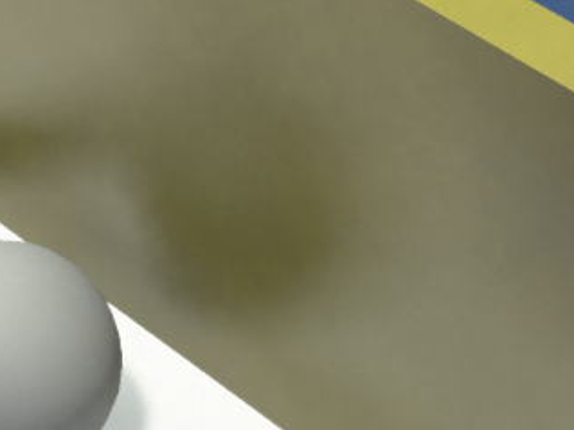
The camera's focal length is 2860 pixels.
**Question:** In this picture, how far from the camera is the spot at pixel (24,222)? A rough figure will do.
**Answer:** Roughly 84 cm from the viewpoint.

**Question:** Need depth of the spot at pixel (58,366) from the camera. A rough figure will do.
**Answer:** The spot at pixel (58,366) sits about 75 cm away.

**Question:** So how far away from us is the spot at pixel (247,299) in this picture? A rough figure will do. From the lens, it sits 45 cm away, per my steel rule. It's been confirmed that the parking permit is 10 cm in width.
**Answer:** 45 cm, as you mentioned.

